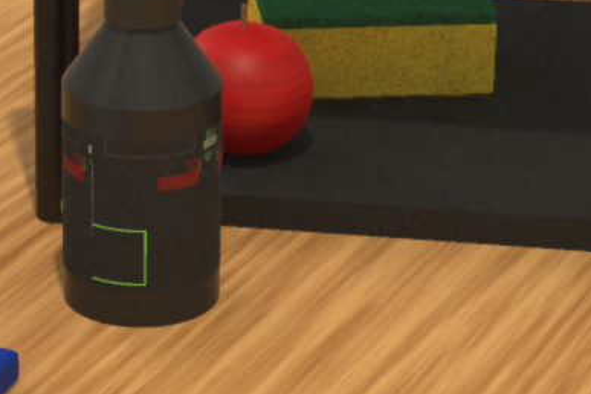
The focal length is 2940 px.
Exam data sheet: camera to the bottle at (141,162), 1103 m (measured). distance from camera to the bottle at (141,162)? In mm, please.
1103 m can't be right. It looks like about 1103 millimetres.
